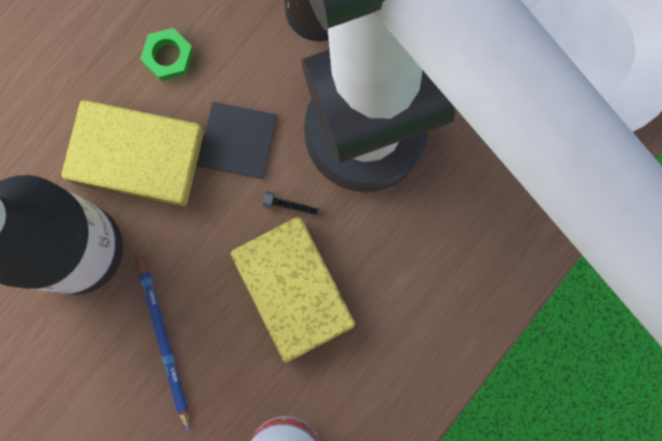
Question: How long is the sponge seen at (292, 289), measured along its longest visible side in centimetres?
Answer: roughly 9.8 centimeters

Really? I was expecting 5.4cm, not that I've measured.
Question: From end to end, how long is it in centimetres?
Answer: roughly 9.8 centimeters

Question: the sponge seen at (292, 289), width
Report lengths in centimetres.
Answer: roughly 6.4 centimeters

